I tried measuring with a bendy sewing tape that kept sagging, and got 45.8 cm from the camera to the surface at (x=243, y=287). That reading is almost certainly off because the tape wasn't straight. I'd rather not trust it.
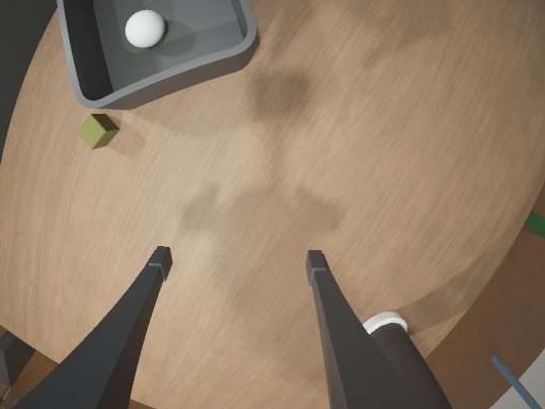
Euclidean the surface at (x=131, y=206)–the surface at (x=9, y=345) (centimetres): 112.1
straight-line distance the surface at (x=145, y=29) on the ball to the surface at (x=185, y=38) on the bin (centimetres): 5.3
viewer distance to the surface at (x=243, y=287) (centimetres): 36
